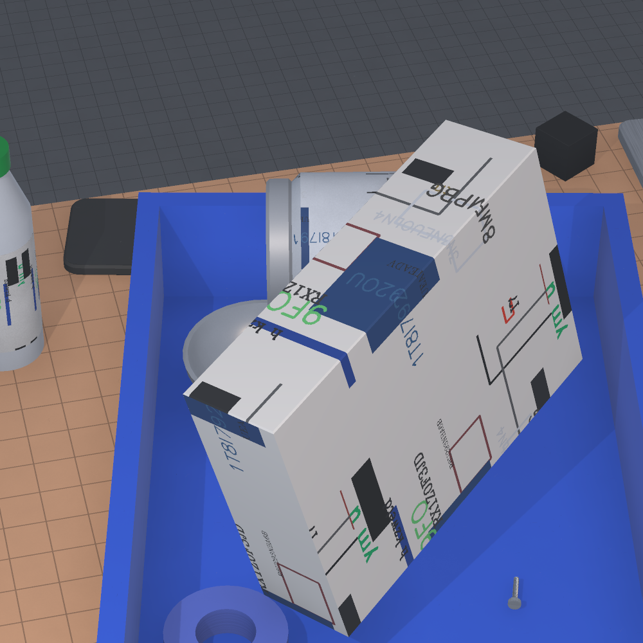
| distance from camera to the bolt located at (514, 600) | 119 centimeters |
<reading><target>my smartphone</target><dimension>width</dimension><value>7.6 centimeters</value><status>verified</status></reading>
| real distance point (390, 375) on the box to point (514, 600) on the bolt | 17 centimeters |
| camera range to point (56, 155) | 288 centimeters |
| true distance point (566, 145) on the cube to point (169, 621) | 49 centimeters |
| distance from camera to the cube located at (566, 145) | 148 centimeters |
